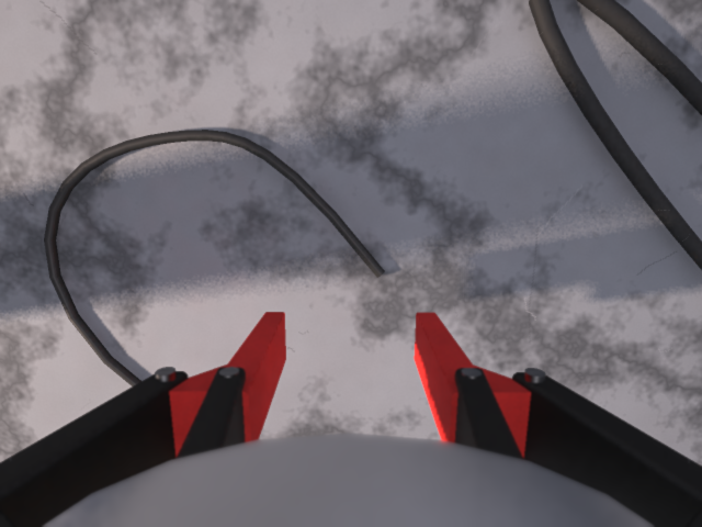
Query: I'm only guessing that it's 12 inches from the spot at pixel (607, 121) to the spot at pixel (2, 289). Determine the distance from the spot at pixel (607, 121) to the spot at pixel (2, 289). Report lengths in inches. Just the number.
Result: 10.6
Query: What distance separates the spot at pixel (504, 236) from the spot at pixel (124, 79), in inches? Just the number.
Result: 6.7
